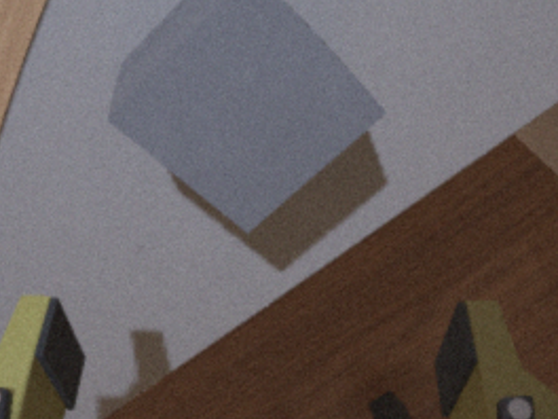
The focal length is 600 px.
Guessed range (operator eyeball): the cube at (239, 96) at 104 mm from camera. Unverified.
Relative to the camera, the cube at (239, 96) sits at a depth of 122 mm.
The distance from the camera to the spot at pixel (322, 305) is 1306 mm.
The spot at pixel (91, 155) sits 168 mm from the camera.
